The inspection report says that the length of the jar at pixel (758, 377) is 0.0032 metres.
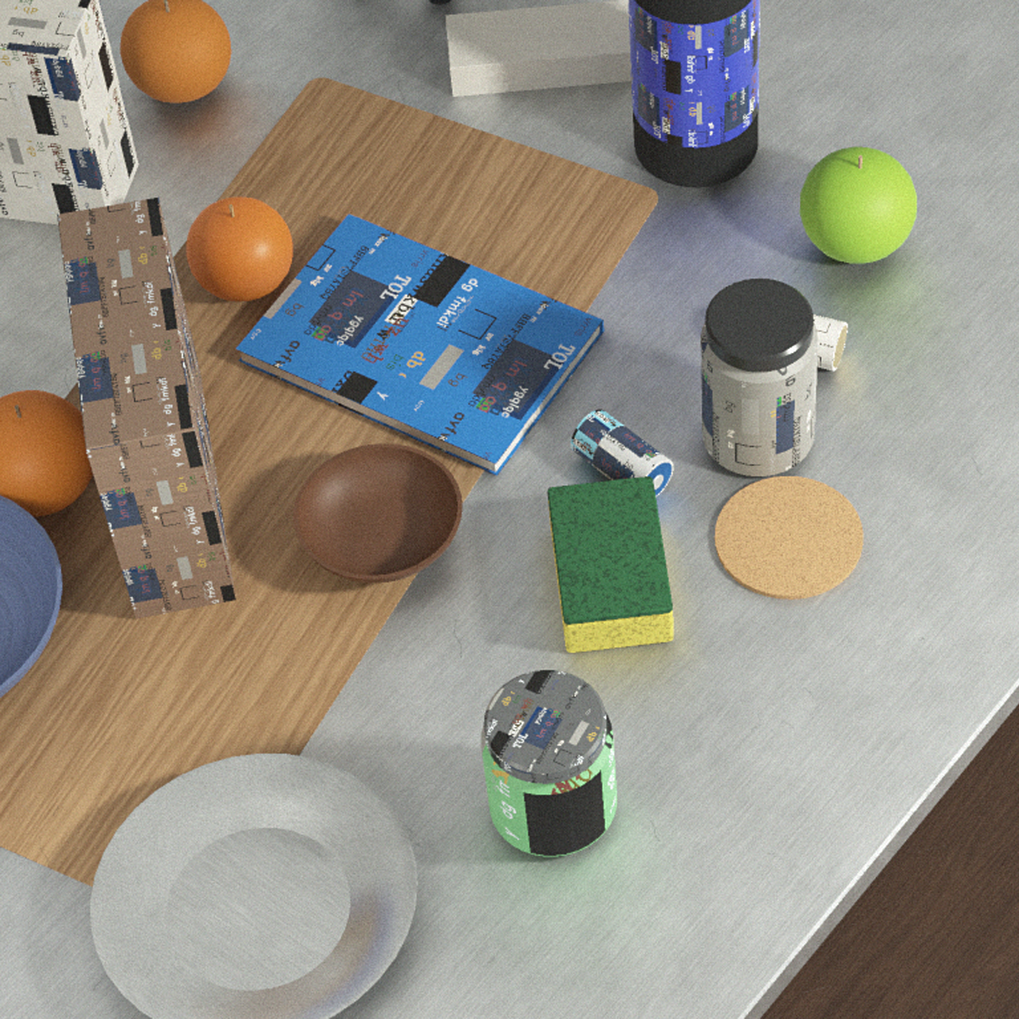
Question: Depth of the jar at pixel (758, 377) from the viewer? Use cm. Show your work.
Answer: 0.0032 metres can't be right, so I'll go by the picture.
True size ≈ 13.1 cm
Opposite edges: (758, 279), (758, 475)
Size in pixels = 475 − 279 = 196 px
Focal length ≈ 2870 px
Depth = focal length × true size / size in pixels = 2870 × 13.1 / 196 = 191.8 cm
